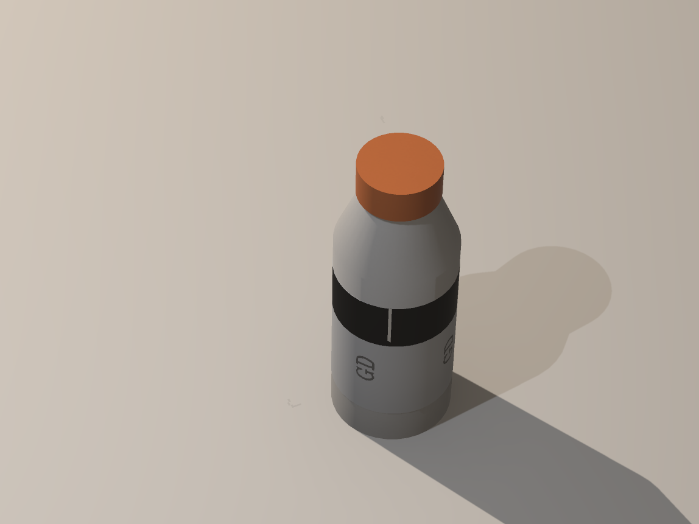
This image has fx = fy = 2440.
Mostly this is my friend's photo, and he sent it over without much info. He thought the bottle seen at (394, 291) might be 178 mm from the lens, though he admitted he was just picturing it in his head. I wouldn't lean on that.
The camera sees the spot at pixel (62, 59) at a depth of 1040 mm.
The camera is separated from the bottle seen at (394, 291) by 842 mm.
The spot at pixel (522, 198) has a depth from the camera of 988 mm.
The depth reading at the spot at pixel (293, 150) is 1005 mm.
